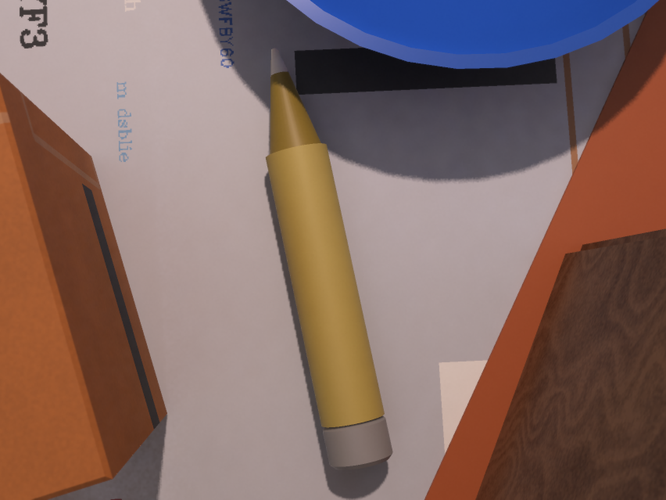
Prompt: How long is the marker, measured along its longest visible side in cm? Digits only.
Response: 9.6

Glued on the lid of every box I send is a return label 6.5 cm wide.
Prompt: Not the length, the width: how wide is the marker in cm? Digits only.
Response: 1.4

